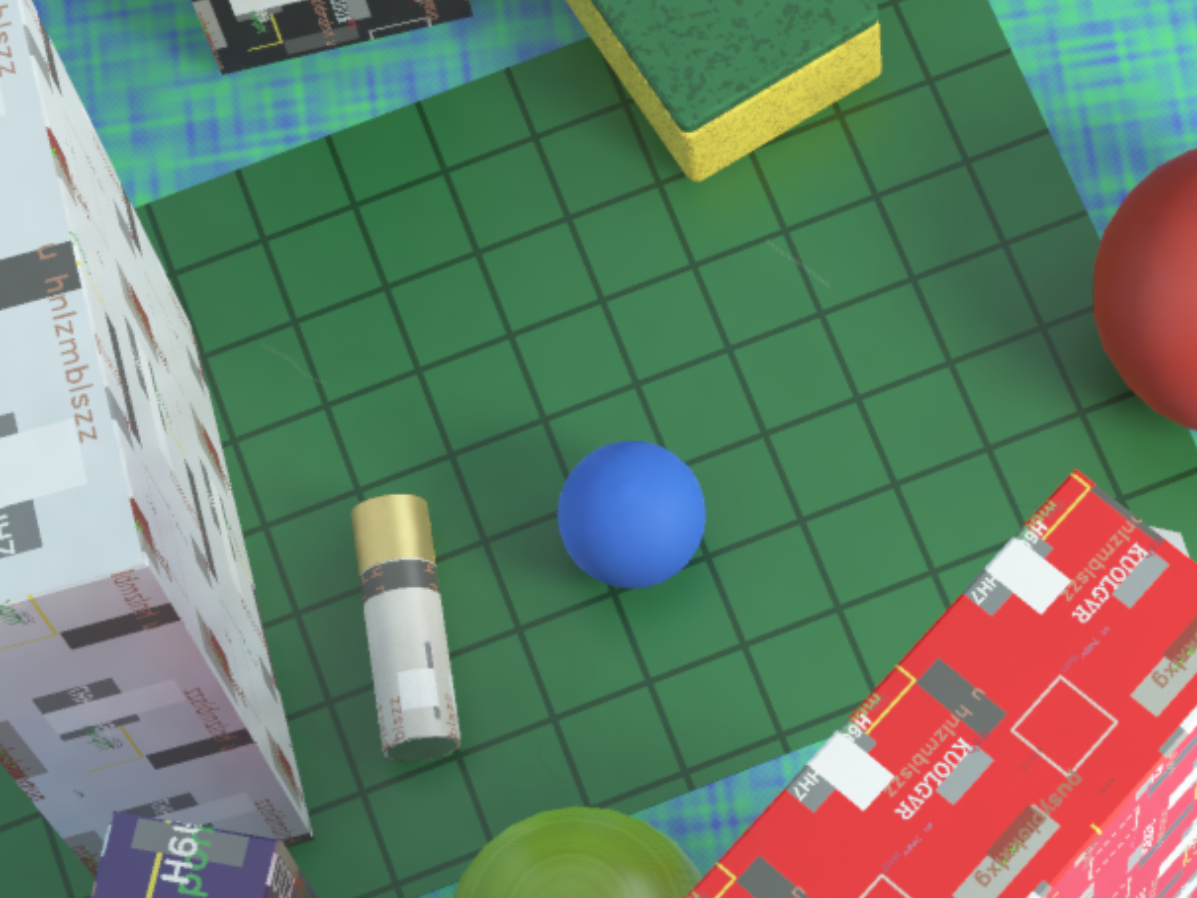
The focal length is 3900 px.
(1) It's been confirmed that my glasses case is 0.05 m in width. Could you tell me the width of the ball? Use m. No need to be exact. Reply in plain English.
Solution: I'd put it at 0.04 m.
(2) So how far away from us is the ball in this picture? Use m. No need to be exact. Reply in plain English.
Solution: It's roughly 1.03 m from the lens.
